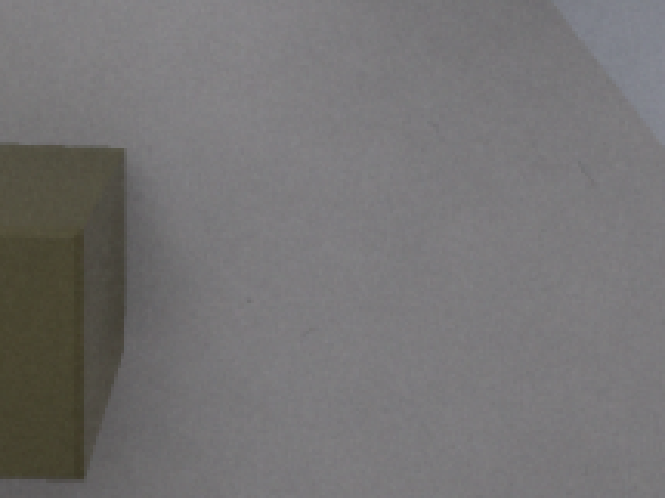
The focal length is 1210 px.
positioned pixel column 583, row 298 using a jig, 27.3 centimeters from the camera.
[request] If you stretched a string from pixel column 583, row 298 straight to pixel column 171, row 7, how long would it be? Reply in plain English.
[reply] I get 11.1 centimeters.
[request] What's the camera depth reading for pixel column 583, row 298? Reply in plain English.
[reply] It's 27.3 centimeters away.
